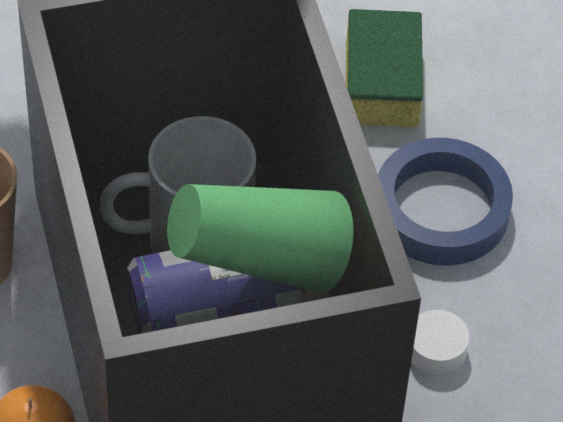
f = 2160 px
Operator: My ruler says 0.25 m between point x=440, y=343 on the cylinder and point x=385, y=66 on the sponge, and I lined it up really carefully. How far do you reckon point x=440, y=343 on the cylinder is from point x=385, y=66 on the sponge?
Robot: 0.25 m
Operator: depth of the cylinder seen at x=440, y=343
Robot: 1.57 m
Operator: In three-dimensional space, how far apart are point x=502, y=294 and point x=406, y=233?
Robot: 0.09 m
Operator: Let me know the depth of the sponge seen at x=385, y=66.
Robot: 1.7 m
